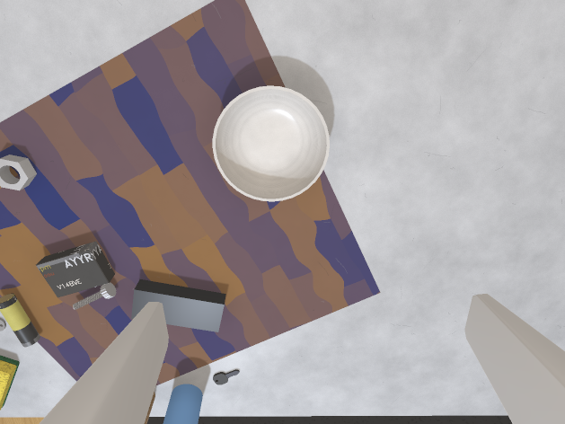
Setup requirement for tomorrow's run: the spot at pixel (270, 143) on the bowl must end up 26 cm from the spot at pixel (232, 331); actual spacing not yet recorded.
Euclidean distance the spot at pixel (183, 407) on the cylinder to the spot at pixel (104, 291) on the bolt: 20 cm
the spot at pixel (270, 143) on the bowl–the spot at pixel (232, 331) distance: 27 cm
